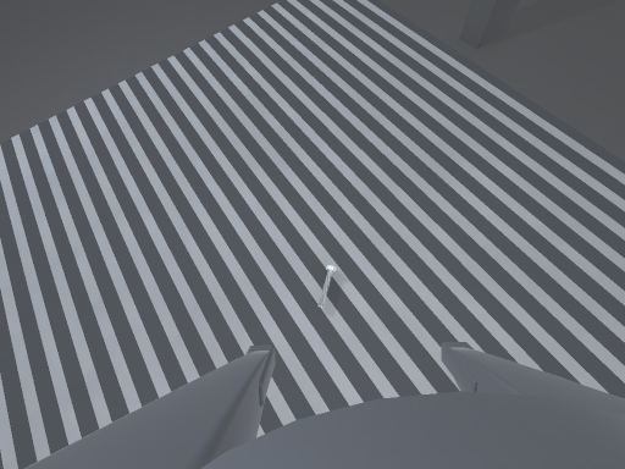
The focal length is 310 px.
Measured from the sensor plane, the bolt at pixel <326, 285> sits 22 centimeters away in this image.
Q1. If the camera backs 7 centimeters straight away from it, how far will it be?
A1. 29 centimeters

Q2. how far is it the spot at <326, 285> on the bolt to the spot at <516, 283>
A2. 13.1 centimeters

